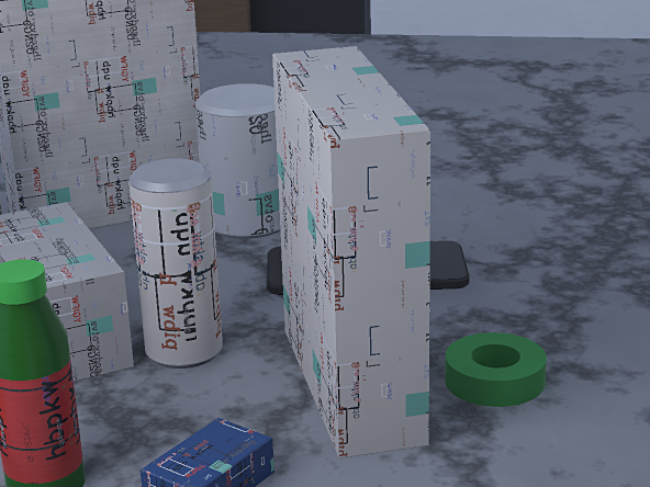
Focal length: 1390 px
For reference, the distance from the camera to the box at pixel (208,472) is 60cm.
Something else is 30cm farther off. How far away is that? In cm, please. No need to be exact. 90cm.
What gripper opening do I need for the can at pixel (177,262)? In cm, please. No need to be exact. 4cm.
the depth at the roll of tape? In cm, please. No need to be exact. 68cm.
